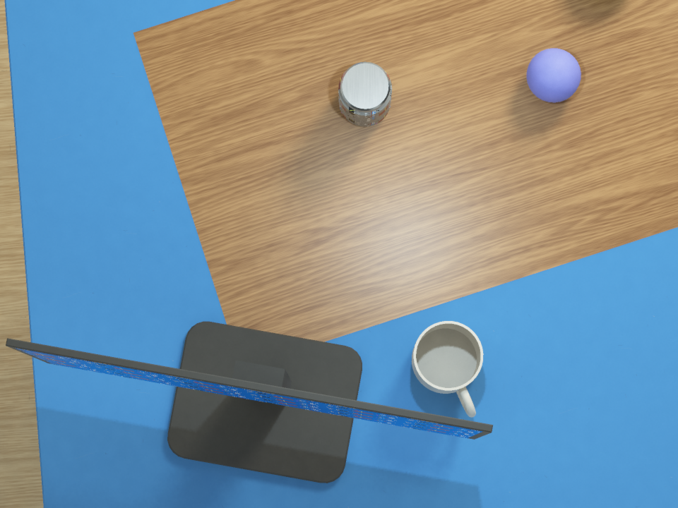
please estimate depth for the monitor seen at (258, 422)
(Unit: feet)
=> roughly 8.6 ft
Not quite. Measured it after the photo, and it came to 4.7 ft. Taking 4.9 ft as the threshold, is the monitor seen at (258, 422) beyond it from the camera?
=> no
